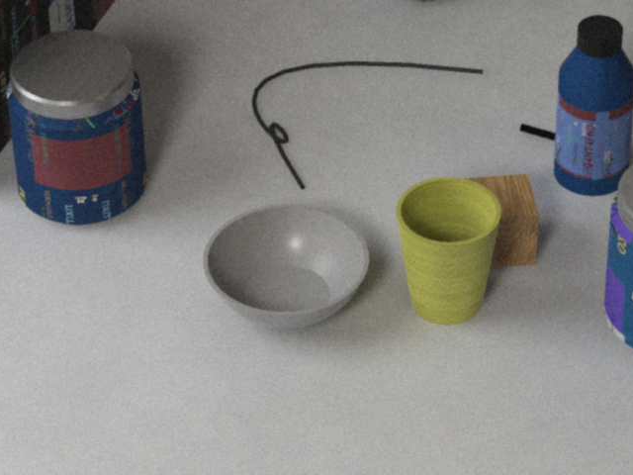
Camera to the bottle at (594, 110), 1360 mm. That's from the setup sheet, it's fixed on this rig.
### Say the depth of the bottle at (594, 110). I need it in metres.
1.36 m

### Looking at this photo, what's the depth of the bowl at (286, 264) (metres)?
approximately 1.36 m

